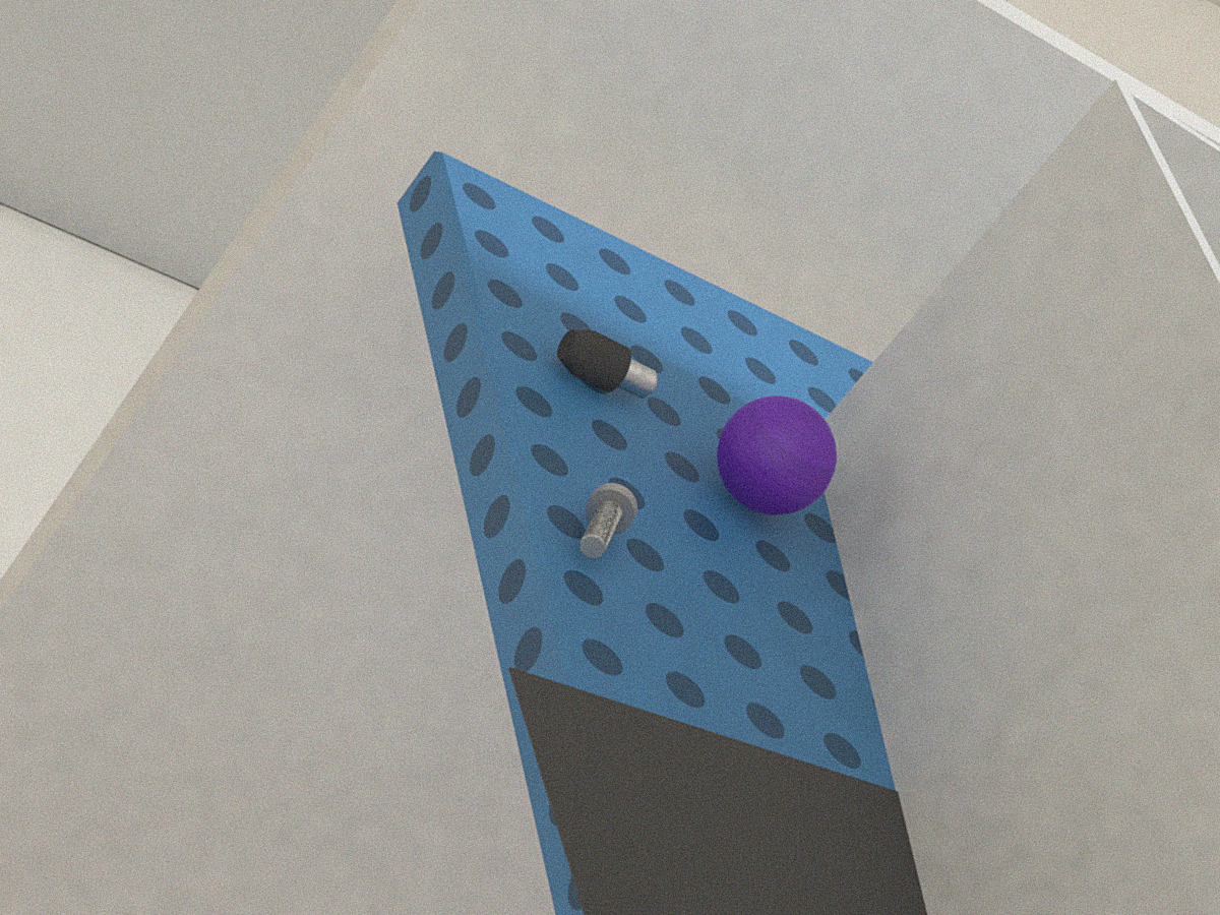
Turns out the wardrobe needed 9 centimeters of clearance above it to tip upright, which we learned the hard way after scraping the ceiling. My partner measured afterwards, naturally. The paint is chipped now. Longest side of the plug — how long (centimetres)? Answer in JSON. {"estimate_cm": 3.6}
